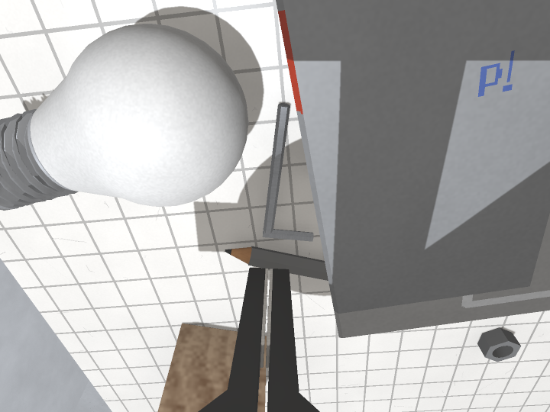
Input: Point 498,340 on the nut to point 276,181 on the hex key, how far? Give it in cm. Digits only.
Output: 15
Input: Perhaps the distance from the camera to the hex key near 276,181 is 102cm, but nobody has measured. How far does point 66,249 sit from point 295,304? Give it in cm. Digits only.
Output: 11
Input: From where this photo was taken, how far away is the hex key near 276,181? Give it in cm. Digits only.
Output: 13
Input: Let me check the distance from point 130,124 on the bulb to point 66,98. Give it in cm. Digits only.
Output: 2
